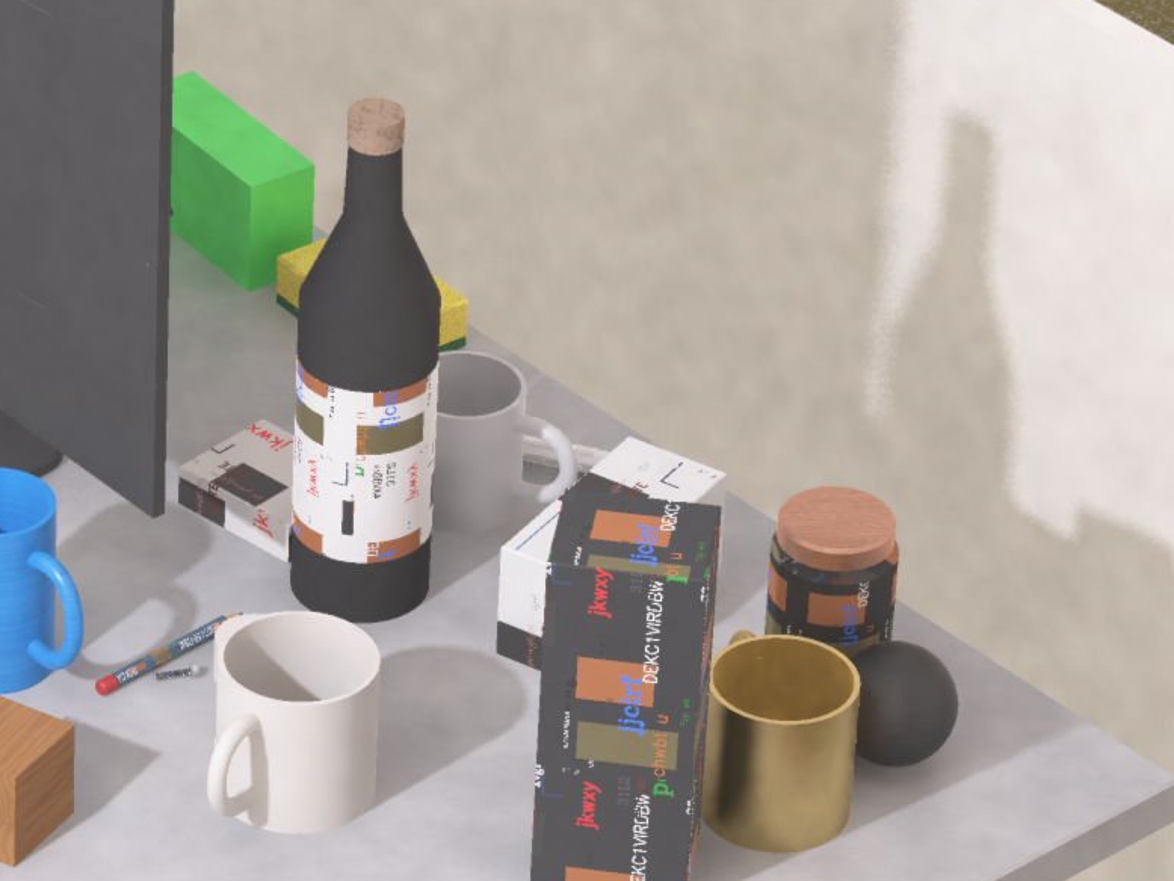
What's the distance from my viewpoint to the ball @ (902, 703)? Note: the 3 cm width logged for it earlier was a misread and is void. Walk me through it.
Real size ≈ 5.3 cm
Edges: (858, 706), (956, 700)
Apparent size = sqrt((956 - 858)^2 + (706 - 700)^2) = 98 px
Focal length ≈ 7800 px
Distance from the camera = focal length * real size / apparent size = 7800 * 5.3 / 98 = 421.8 cm
